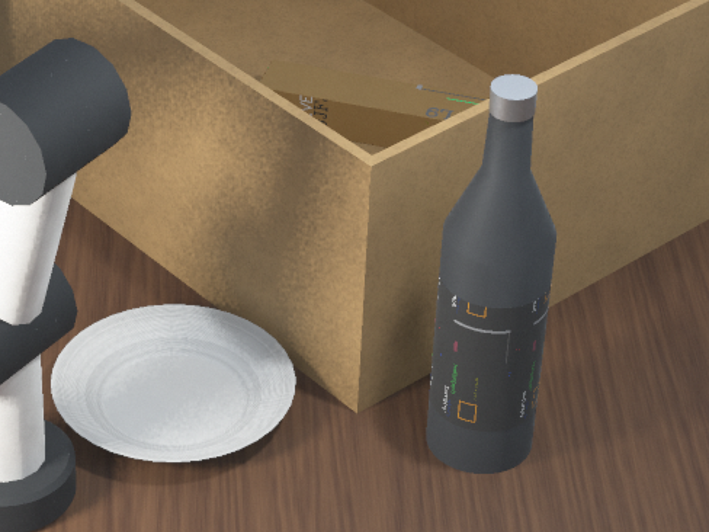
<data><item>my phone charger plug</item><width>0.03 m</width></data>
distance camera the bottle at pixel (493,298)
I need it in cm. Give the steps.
Physical size ~ 7.4 cm
Opposite edges: (440, 268), (551, 280)
Size in the image = sqrt((551 - 440)**2 + (280 - 268)**2) = 112 px
Focal length ~ 2380 px
Depth = focal length * physical size / size in the image = 2380 * 7.4 / 112 = 157.2 cm
